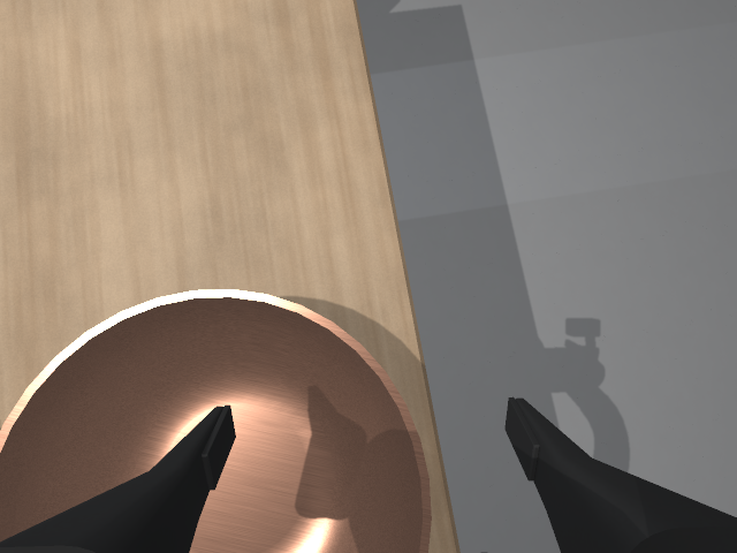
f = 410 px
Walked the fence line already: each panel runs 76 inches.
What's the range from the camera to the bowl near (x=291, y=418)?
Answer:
roughly 6.8 inches
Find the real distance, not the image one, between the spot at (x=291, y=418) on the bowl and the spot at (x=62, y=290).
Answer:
roughly 4.5 inches
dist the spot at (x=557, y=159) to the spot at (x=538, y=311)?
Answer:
roughly 18 inches
